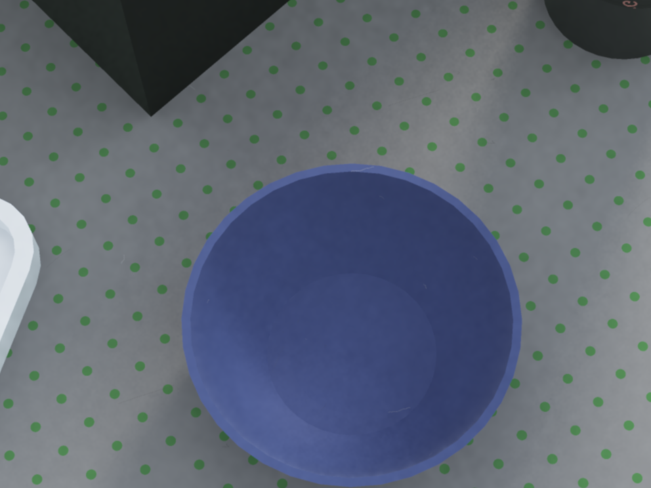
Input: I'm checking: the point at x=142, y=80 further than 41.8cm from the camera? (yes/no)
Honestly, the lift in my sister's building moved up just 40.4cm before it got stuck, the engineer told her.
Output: yes
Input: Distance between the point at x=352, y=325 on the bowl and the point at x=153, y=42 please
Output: about 12.3cm
